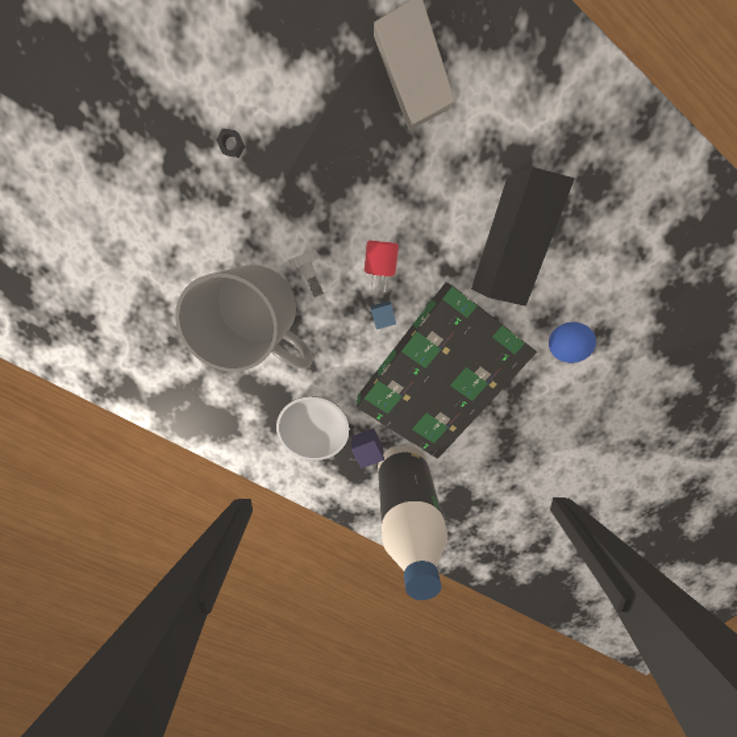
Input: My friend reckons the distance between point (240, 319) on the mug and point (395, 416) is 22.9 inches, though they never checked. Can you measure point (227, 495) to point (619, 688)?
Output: Straight line: 82.2 inches.
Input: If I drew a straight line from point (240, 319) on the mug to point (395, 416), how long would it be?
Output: About 7.7 inches.
